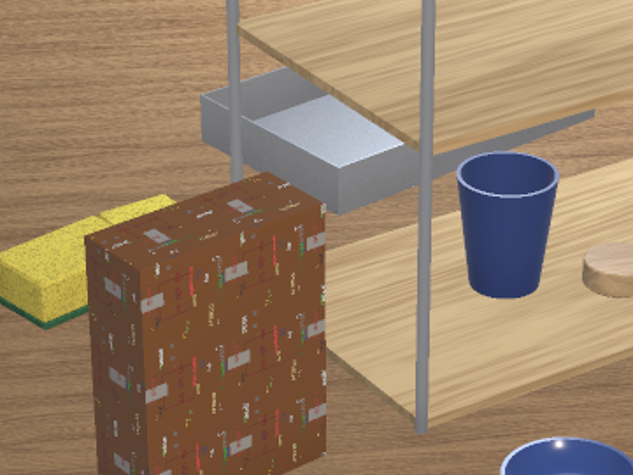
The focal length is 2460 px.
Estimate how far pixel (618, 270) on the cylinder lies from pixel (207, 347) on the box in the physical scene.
about 0.43 metres
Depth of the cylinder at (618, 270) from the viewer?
about 1.91 metres
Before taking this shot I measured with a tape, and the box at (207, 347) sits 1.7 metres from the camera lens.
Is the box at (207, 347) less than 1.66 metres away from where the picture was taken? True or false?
false
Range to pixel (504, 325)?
about 1.97 metres
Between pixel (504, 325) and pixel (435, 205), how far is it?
about 0.23 metres
